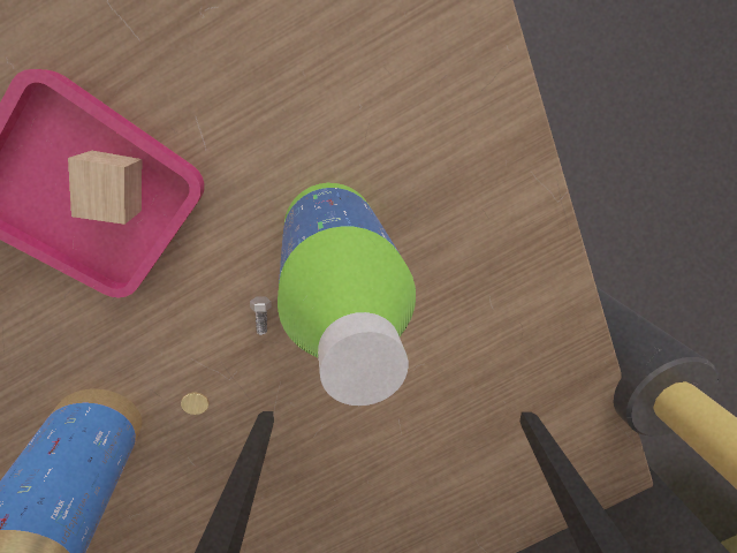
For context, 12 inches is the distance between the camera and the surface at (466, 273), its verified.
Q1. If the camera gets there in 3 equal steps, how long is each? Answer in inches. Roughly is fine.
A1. 4 inches

